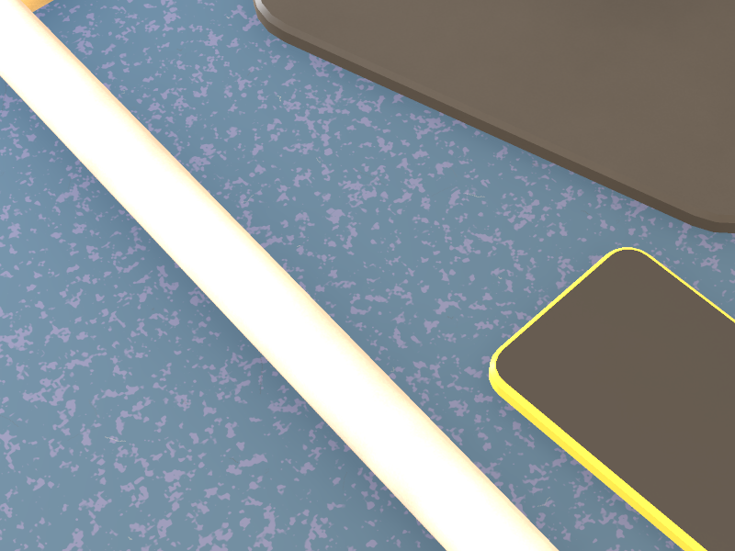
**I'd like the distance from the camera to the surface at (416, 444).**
57.5 cm

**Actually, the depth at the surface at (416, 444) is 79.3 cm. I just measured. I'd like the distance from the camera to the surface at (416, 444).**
79.3 cm

